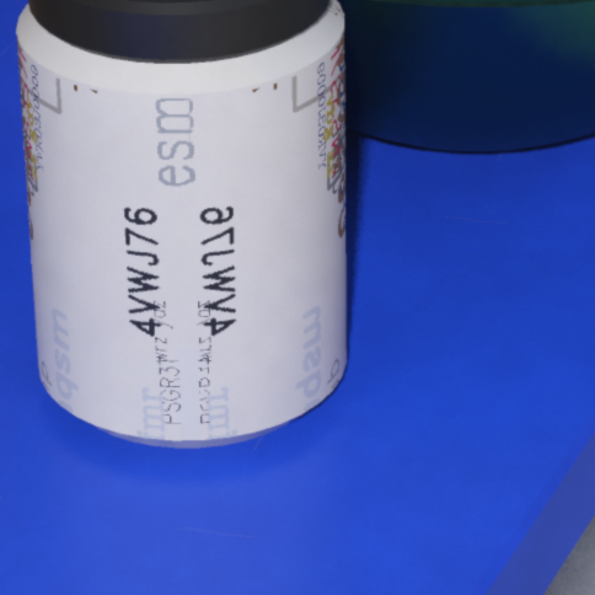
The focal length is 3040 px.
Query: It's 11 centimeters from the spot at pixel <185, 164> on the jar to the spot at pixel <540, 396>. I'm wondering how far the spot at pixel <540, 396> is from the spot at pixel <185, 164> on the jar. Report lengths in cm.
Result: 11 centimeters.
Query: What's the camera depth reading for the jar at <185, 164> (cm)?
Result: 63.2 centimeters.
